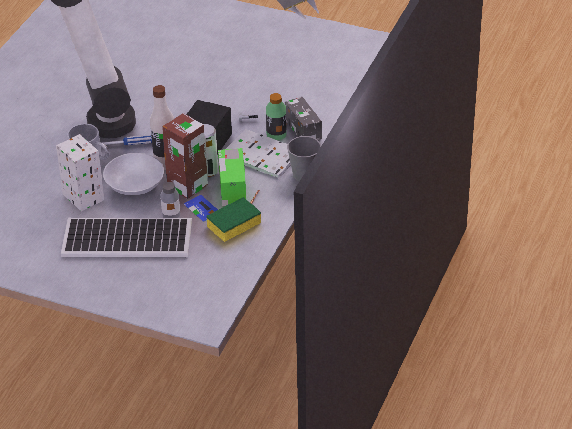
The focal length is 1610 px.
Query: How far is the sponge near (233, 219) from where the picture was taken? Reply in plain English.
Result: Depth: 3.86 metres.
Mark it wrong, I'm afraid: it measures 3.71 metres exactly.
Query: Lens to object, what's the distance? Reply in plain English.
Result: No need to estimate: it's 3.71 metres.
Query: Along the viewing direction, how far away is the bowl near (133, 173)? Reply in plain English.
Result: It's 3.89 metres away.
